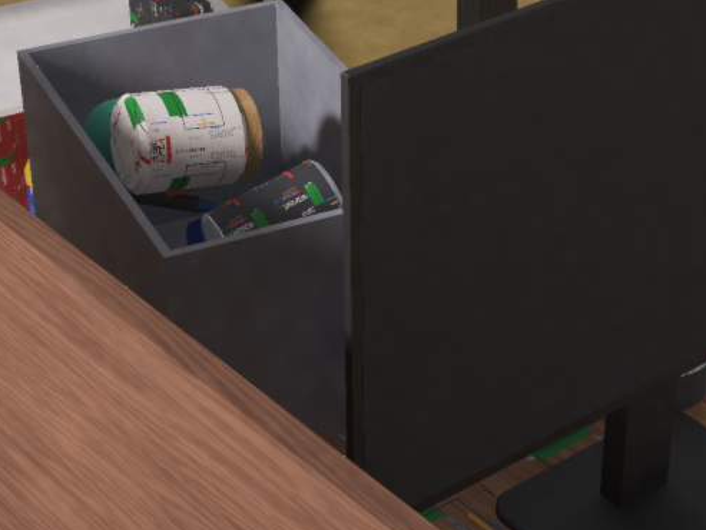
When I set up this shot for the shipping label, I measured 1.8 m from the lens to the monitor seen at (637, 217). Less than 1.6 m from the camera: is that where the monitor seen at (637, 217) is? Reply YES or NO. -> NO
